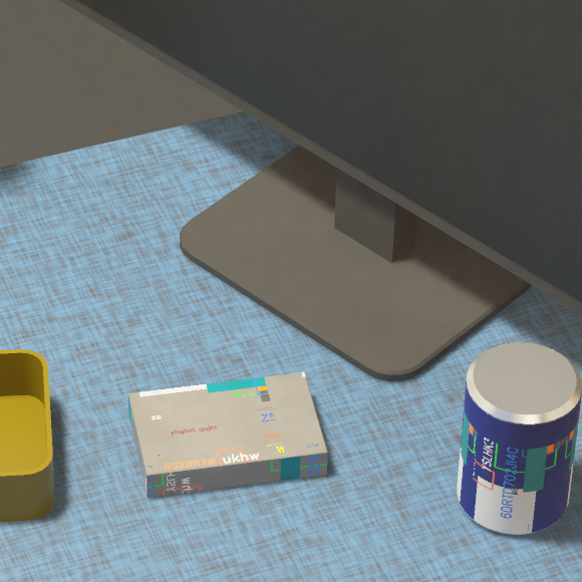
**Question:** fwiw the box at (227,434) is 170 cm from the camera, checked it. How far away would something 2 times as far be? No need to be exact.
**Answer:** 340 cm

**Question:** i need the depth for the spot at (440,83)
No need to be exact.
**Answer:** 169 cm

